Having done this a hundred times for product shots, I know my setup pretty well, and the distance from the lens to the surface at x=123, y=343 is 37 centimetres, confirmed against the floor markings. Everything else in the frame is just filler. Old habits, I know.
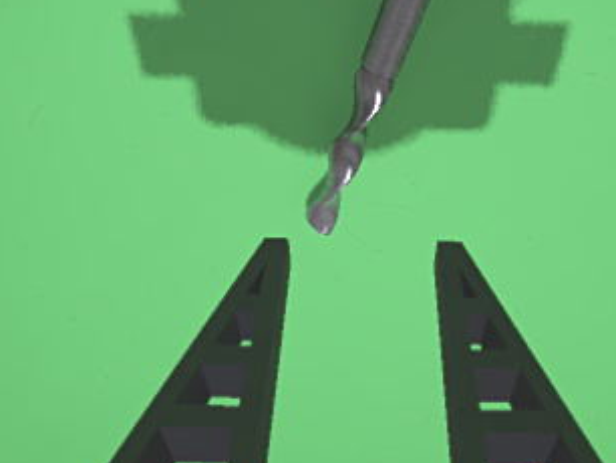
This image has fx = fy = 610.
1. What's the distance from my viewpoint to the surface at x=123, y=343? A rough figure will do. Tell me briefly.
The camera sees the surface at x=123, y=343 at a depth of 37 centimetres.
